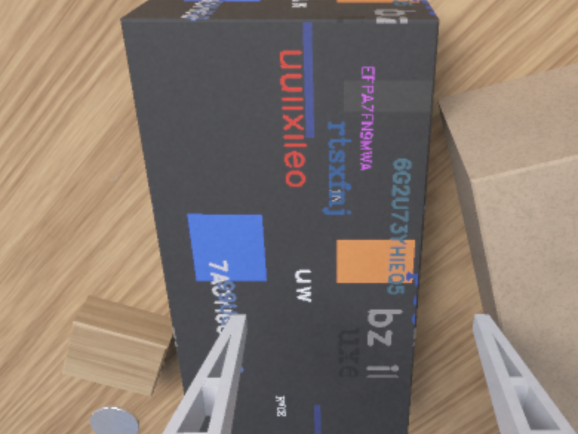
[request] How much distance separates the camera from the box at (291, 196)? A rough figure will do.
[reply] 8 in.
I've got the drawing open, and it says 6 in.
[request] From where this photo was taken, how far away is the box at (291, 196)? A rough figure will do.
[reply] 6 in.
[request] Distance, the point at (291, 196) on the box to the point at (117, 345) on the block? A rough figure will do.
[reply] 3 in.
